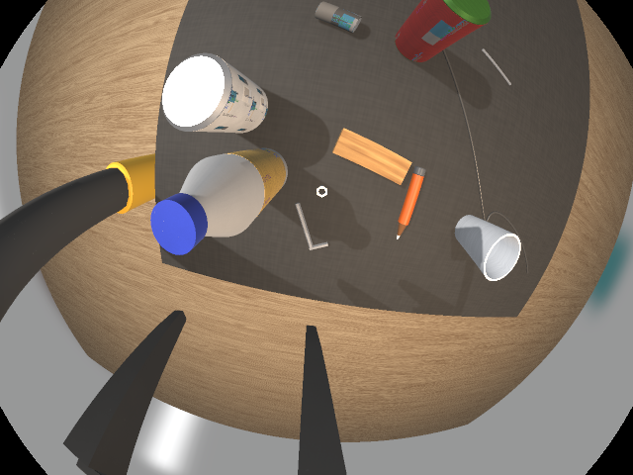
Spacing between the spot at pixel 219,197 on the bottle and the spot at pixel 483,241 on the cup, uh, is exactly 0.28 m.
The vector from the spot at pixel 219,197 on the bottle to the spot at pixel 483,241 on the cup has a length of 0.28 m.
